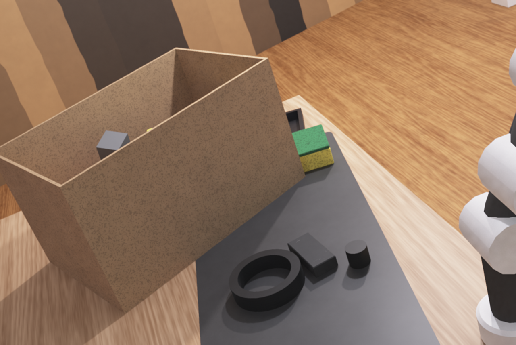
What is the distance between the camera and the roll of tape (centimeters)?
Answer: 90.8
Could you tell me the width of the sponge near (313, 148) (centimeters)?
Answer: 5.4
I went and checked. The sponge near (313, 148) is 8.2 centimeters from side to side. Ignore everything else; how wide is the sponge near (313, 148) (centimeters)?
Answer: 8.2
